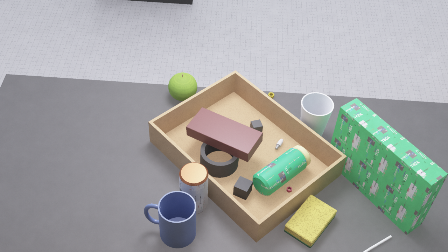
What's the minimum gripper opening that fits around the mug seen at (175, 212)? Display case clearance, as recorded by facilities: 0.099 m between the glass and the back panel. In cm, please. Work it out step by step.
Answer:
Depth ≈ 130.4 cm
Edges: (159, 229), (196, 208)
Apparent span = √((196 - 159)² + (229 - 208)²) = 43 px
Focal length ≈ 590 px
Actual span = depth · apparent span / focal length = 130.4 · 43 / 590 = 9.5 cm
